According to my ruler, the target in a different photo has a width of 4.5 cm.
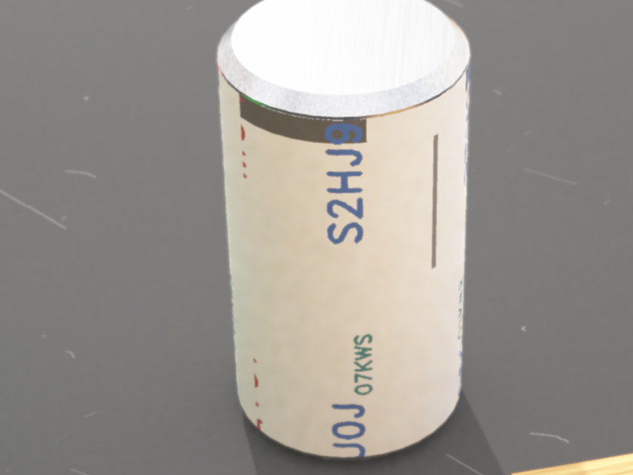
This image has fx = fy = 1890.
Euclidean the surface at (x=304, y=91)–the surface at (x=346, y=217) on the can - 3.6 cm
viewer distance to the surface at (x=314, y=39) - 49.2 cm
